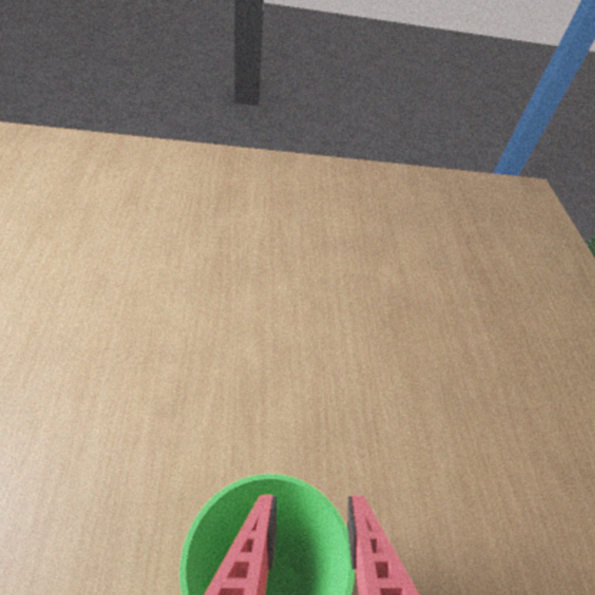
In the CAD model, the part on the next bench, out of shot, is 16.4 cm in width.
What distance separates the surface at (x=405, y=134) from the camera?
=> 266.7 cm.
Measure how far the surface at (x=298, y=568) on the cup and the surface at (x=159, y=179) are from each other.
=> Somewhere around 48.9 cm.
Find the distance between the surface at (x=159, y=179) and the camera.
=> Roughly 60.6 cm.
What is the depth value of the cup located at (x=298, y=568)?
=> About 30.5 cm from the camera.
